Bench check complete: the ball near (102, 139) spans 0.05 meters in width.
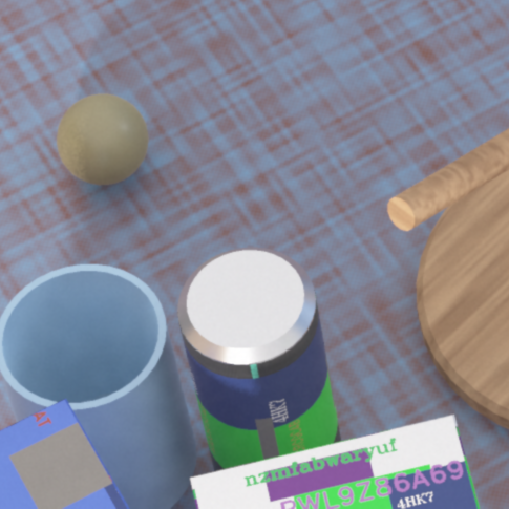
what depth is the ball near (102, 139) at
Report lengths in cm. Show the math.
Physical span ≈ 5.0 cm (from the question)
Edges: (57, 139), (148, 139)
Apparent span = 148 - 57 = 91 px
Focal length ≈ 3390 px
Depth = focal length * physical span / apparent span = 3390 * 5.0 / 91 = 186.3 cm
